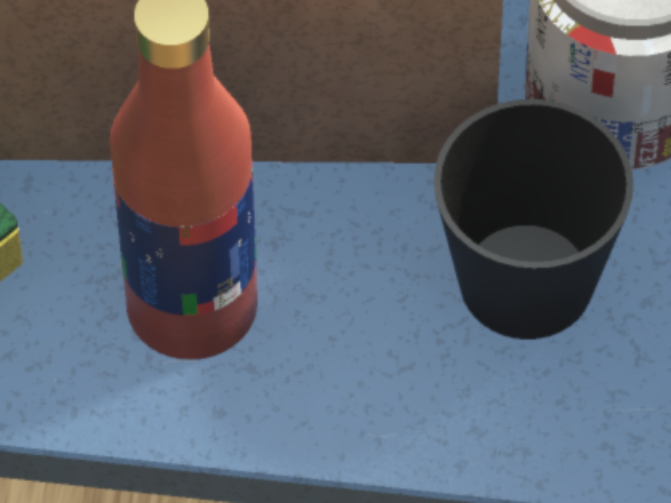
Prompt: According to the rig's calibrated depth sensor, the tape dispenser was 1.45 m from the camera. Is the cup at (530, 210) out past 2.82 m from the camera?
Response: no

